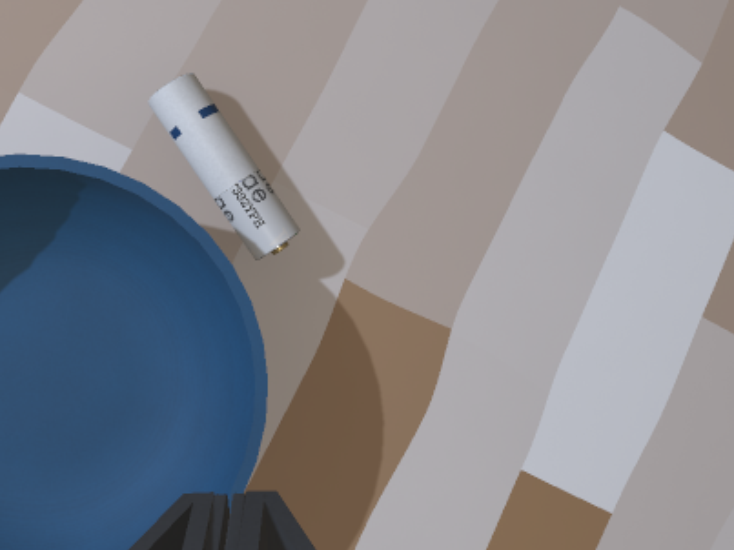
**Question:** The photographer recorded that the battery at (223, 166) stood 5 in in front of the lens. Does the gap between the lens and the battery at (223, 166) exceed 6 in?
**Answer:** No

